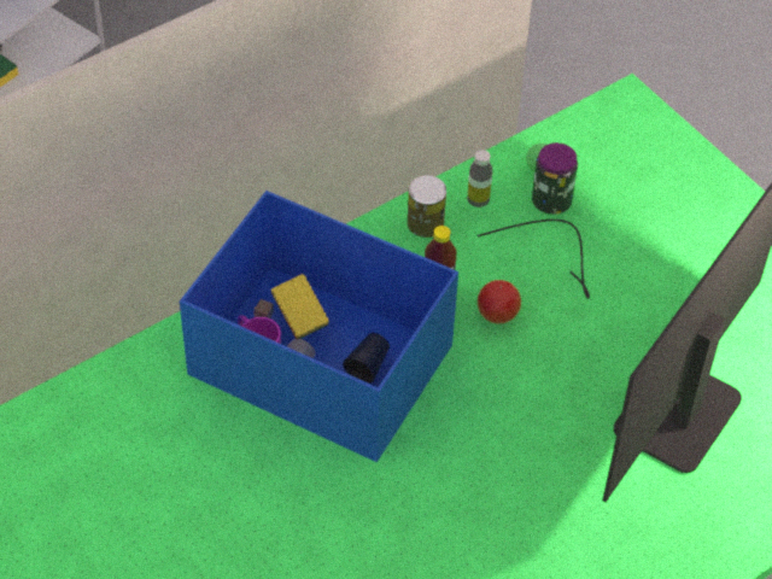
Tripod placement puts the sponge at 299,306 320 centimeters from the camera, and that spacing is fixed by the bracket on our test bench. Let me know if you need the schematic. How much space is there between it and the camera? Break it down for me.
Distance ≈ 320.0 cm (from the question)
Answer: 320.0 cm
